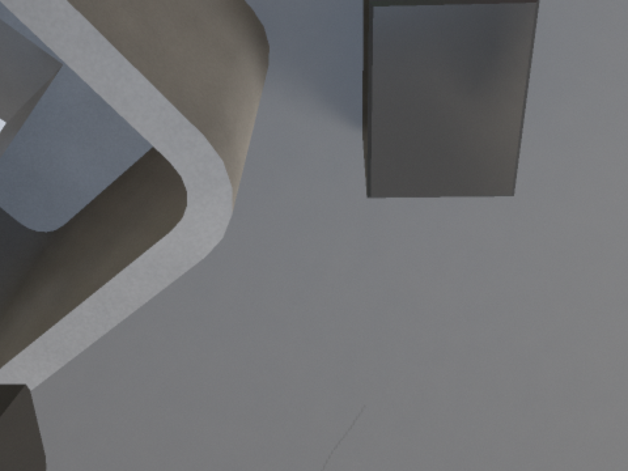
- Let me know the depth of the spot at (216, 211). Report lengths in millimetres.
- approx. 130 mm
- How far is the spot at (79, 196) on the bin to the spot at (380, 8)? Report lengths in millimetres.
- approx. 114 mm
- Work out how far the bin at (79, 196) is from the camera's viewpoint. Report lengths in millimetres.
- approx. 220 mm
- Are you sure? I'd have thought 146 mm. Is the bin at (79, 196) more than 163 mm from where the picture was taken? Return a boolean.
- true
